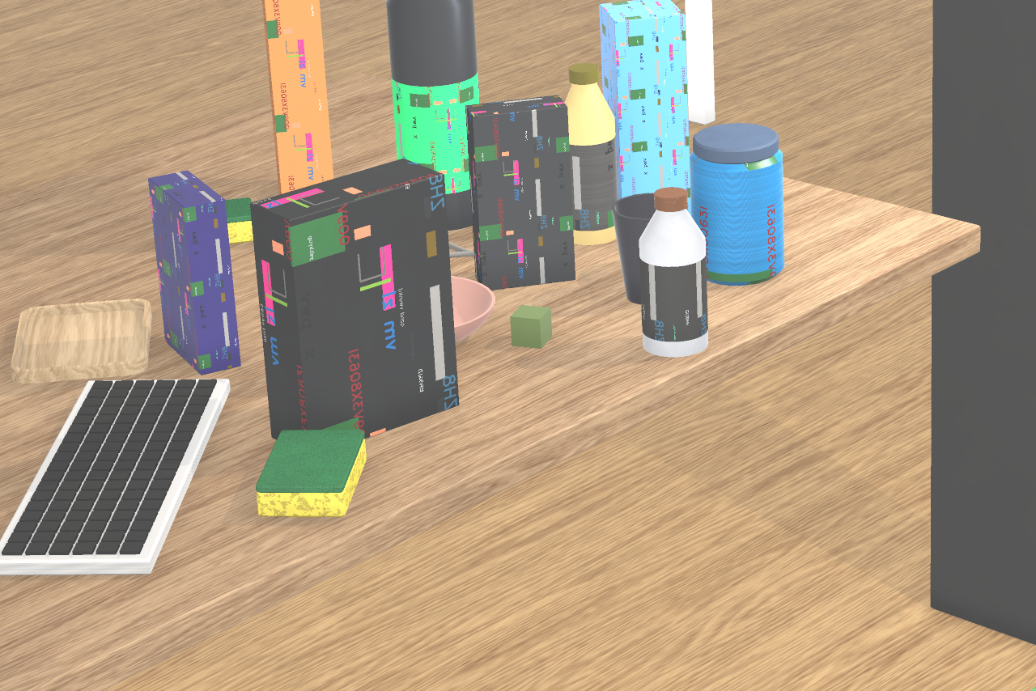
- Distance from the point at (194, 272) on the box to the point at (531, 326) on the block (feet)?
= 1
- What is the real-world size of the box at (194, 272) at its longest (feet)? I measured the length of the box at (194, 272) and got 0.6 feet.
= 0.6
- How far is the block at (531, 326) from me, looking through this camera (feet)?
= 8.5
